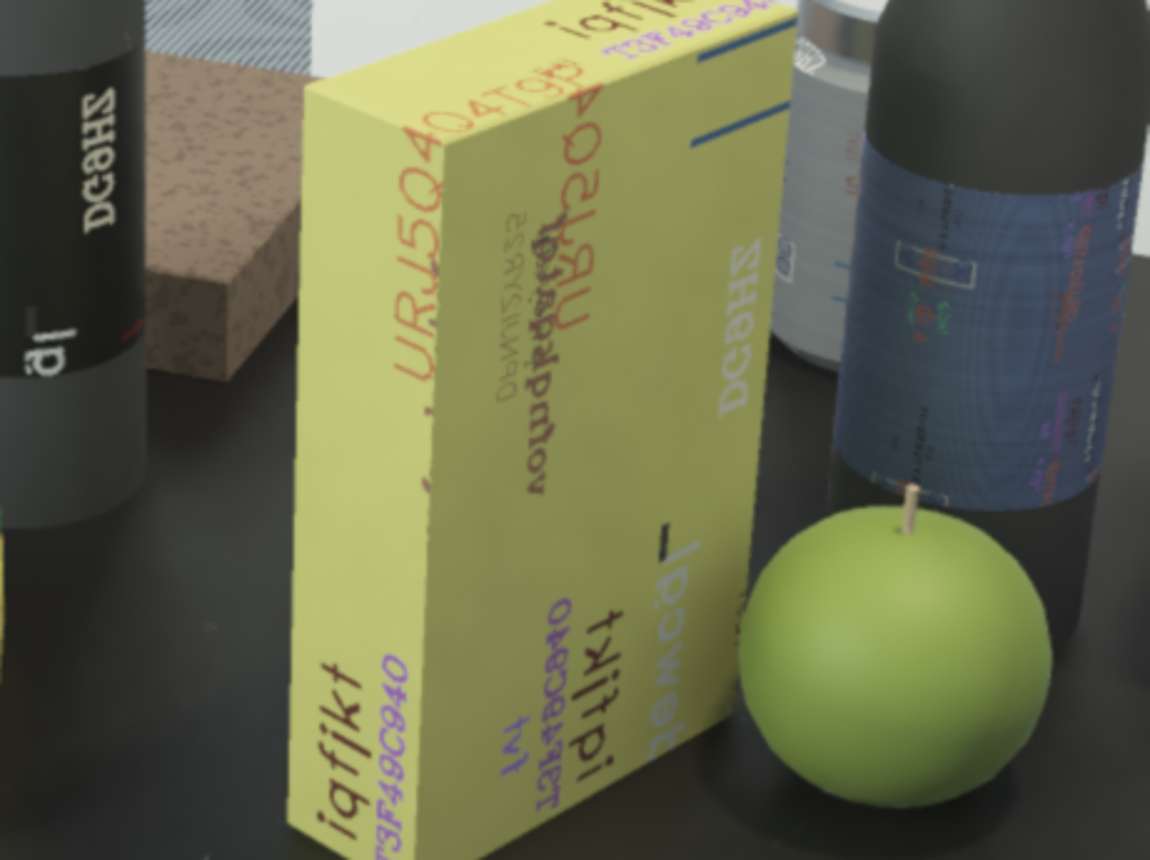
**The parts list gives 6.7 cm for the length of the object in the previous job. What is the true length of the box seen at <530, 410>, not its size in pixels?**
17 cm.

